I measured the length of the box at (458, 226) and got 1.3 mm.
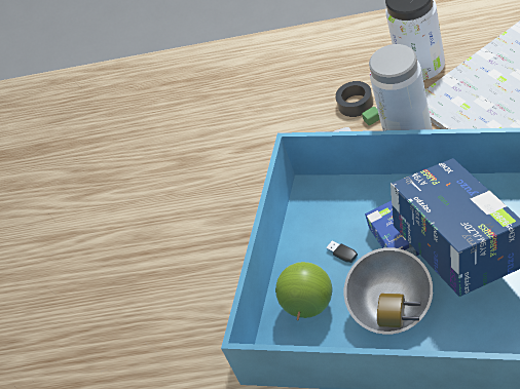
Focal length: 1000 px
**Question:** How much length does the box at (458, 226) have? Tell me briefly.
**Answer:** I think there's been a mix-up: it looks like 147 mm, not 1.3 mm.

